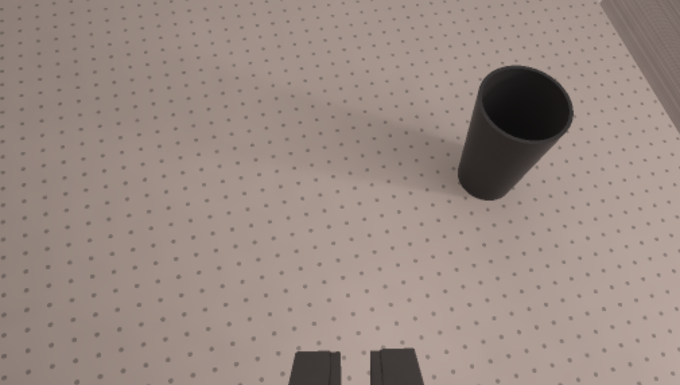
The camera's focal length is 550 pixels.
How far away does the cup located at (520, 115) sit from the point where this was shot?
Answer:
The camera is 455 mm from the cup located at (520, 115).
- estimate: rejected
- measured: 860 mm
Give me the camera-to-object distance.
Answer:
Based on your figure, 860 mm.
